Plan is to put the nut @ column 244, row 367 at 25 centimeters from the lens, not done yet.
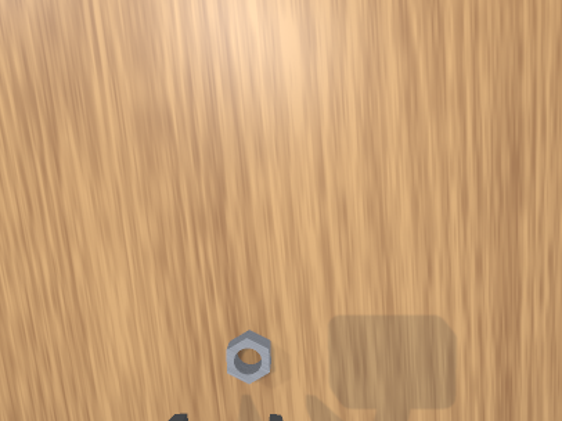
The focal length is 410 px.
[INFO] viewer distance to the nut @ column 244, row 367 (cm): 19
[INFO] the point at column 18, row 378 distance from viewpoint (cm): 20
